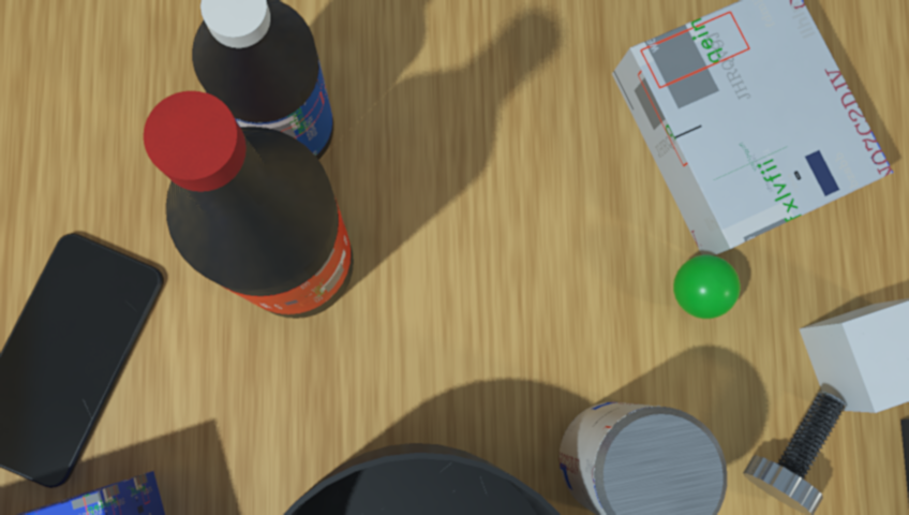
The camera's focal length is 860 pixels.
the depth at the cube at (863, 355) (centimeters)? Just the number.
53
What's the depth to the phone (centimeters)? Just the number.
55
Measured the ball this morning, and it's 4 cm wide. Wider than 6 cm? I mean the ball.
no
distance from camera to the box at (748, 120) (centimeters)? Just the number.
54
